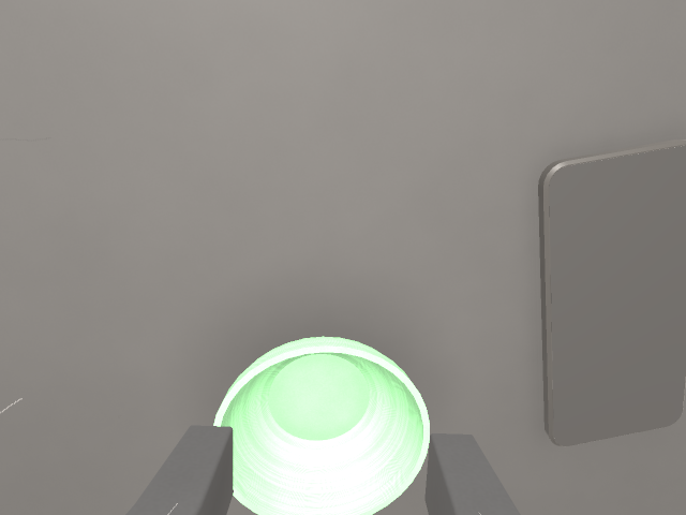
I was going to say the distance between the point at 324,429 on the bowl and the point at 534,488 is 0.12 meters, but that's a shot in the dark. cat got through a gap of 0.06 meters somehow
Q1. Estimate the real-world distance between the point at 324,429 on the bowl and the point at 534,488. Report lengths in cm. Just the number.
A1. 13.4

